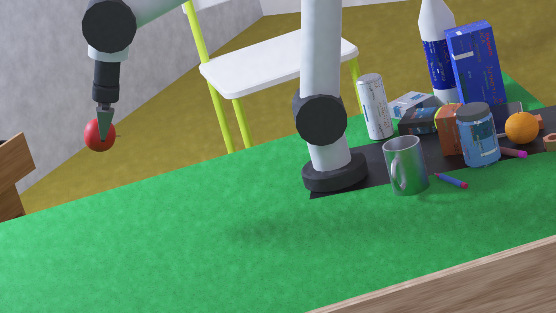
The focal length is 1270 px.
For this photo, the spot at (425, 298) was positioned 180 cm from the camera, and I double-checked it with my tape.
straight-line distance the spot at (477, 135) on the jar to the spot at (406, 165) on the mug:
15 cm
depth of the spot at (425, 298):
180 cm
